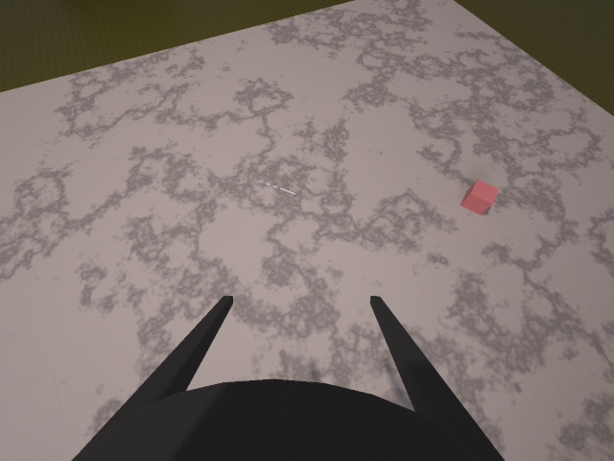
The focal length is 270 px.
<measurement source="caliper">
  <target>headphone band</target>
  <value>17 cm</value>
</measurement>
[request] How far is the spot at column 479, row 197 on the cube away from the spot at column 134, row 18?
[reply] 245.9 cm.
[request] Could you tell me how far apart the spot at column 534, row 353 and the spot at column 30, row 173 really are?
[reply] 74.2 cm.
